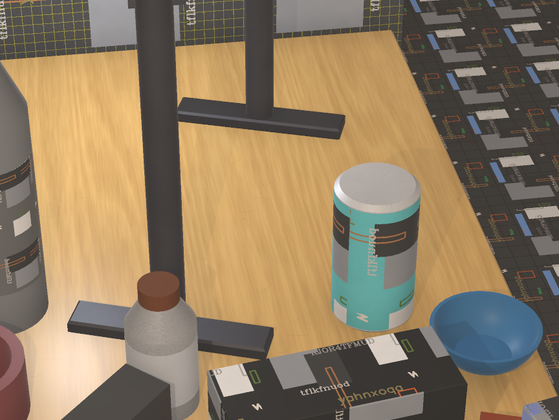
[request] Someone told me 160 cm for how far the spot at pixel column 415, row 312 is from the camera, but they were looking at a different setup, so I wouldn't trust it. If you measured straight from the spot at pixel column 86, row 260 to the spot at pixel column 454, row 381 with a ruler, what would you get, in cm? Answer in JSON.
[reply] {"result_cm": 38.7}
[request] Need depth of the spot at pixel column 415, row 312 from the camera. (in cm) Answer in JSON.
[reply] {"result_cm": 123.2}
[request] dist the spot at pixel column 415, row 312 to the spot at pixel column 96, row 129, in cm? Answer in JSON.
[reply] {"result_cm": 39.5}
